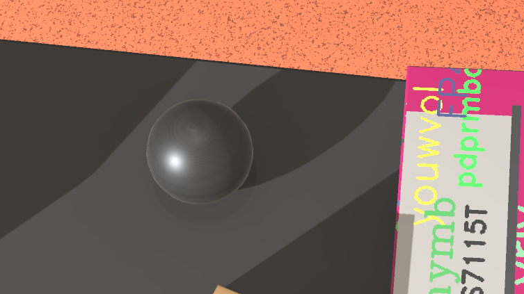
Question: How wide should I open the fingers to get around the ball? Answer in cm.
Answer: 3.5

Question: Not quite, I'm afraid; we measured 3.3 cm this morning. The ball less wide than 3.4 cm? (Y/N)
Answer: Y.

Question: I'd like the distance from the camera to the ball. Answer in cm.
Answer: 49.3

